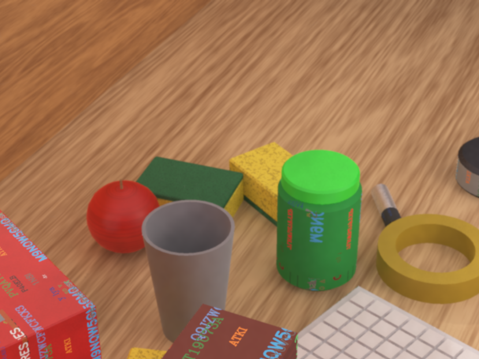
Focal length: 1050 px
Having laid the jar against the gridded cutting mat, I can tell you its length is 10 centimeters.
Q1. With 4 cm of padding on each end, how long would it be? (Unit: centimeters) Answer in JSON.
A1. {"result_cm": 18}

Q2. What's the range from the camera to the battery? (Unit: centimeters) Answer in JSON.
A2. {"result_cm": 81.9}

